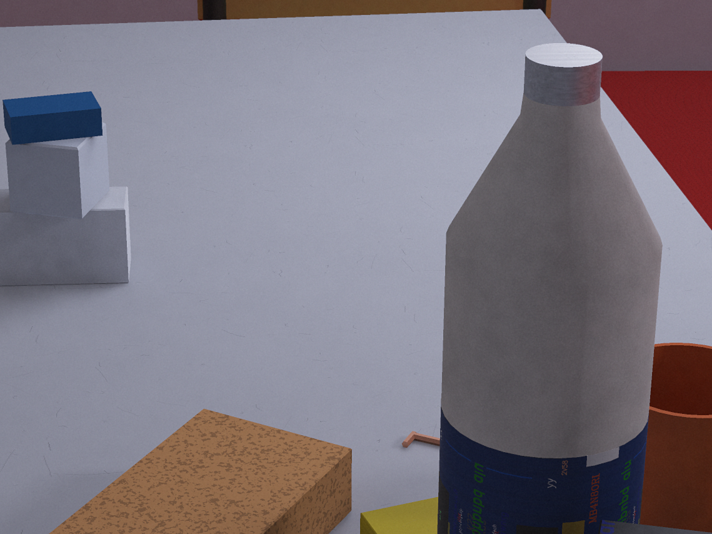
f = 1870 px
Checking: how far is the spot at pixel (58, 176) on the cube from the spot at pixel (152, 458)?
about 29.9 centimeters
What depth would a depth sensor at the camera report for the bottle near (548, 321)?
about 72.9 centimeters
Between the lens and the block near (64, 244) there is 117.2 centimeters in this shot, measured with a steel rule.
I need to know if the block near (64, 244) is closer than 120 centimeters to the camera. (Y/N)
Y
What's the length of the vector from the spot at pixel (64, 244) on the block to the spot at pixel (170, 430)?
about 20.4 centimeters
